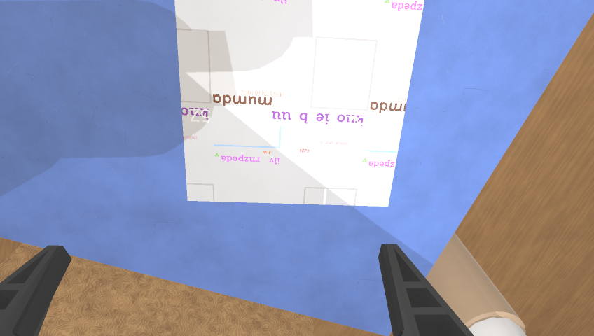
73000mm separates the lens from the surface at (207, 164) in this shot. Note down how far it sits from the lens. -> That 73000mm doesn't fit this picture. I'd estimate 375mm.
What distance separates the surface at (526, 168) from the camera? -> 1131mm.
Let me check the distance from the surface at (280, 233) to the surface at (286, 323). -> 418mm.
